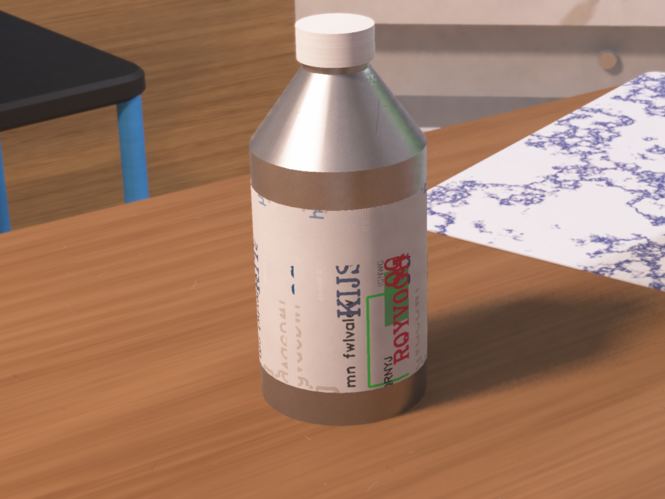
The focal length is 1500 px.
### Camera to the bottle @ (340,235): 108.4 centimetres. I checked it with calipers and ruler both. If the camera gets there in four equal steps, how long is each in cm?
27.1 centimetres.

